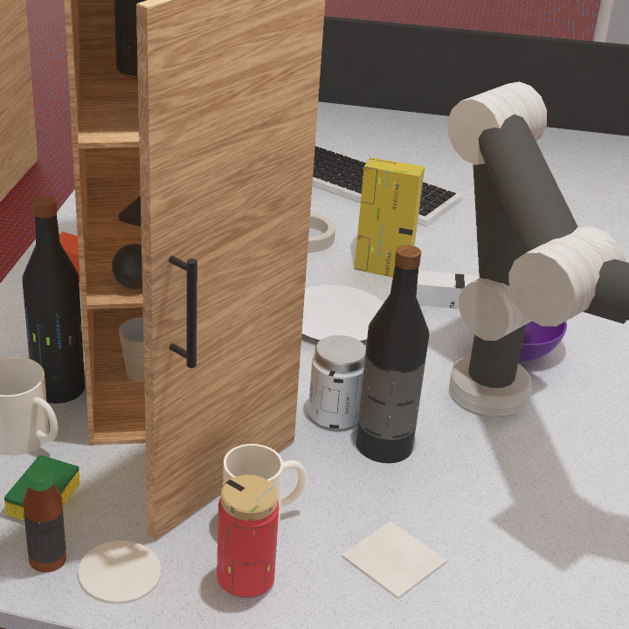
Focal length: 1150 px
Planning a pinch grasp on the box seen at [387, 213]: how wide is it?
0.09 m

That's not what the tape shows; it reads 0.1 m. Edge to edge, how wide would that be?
0.1 m

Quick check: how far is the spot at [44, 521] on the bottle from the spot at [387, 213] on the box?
0.9 m

